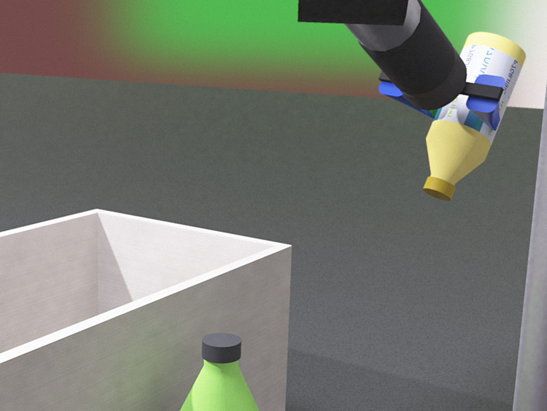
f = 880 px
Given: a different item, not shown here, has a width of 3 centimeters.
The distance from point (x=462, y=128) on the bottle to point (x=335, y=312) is 55 centimeters.
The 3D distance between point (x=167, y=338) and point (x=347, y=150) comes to 235 centimeters.
